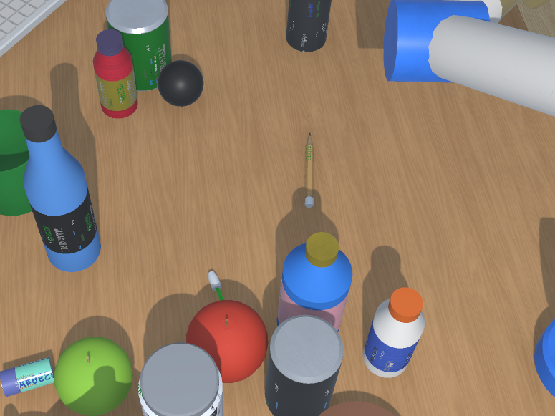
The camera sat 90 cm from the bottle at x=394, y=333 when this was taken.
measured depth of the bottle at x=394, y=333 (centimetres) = 90
